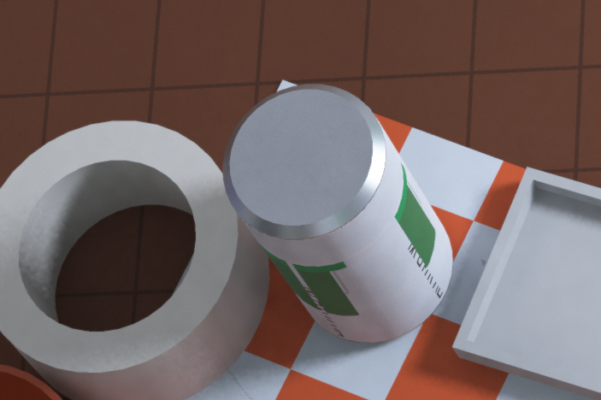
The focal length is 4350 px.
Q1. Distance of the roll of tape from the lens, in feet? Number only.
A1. 5.8

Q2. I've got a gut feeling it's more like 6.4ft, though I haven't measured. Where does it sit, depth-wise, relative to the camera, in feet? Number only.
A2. 5.8

